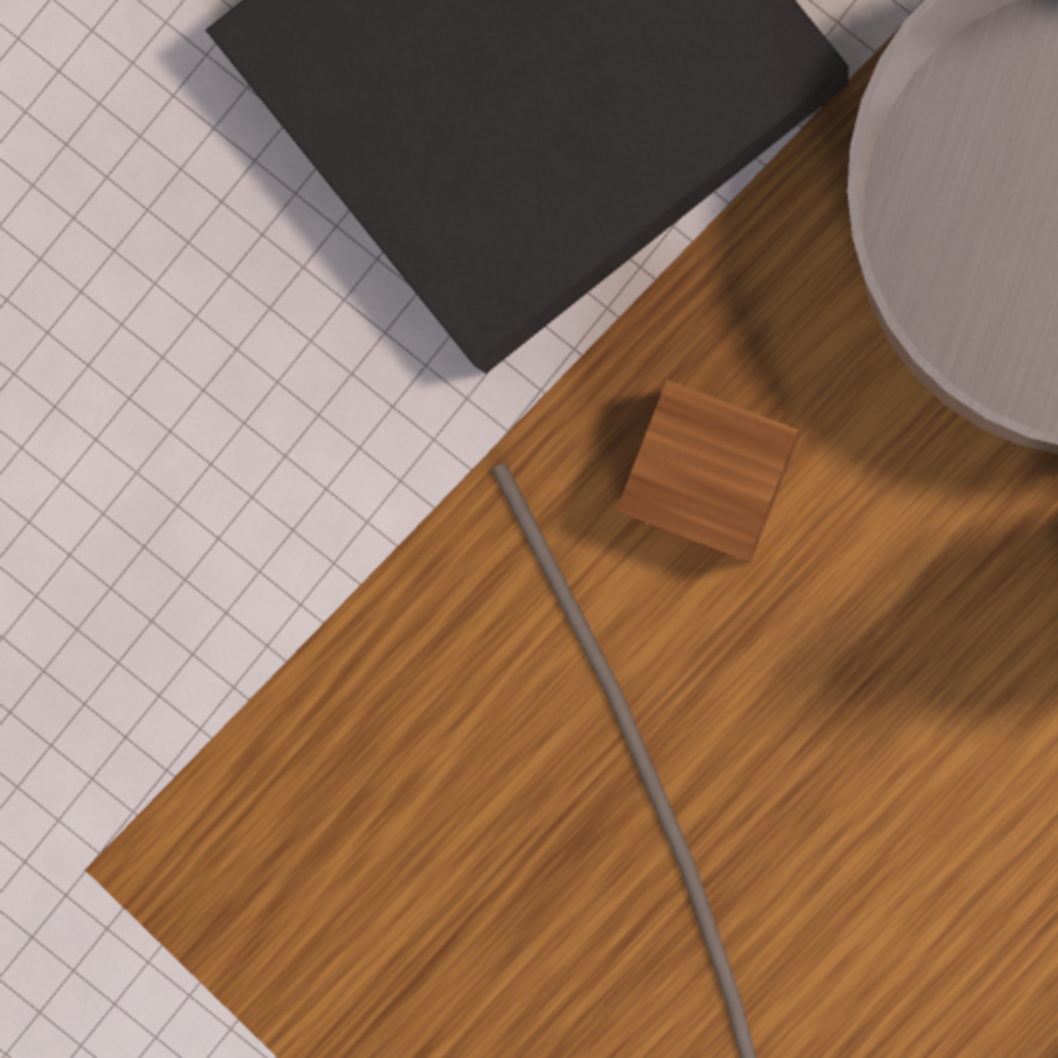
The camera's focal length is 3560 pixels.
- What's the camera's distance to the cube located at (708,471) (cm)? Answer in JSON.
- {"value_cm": 117.6}
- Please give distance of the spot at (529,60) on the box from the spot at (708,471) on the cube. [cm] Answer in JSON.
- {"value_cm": 15}
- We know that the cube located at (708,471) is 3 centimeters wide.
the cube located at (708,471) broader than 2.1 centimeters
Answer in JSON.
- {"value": true}
